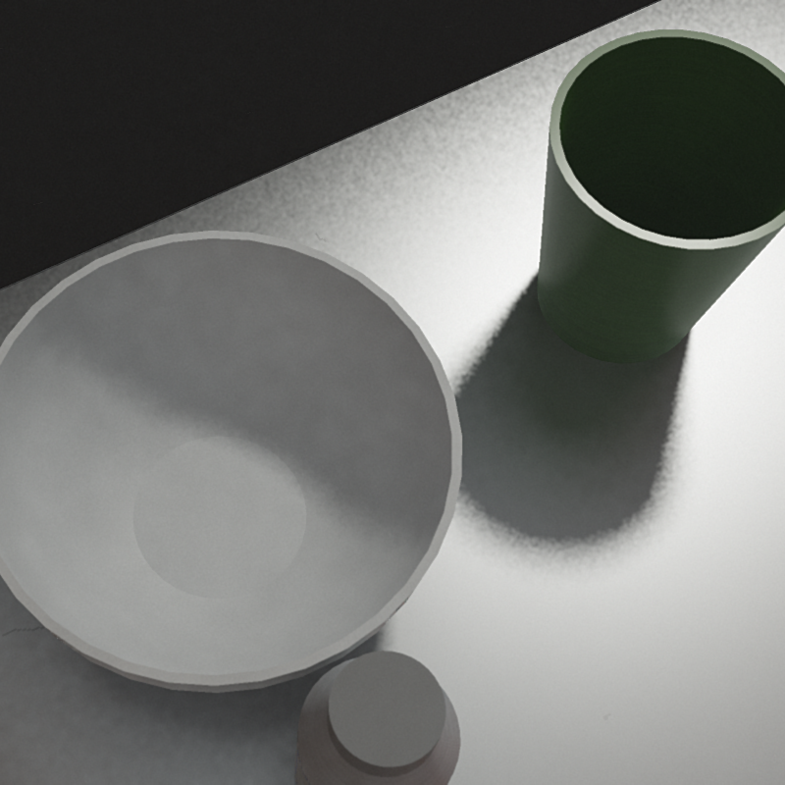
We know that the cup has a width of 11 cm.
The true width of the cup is 11 cm.
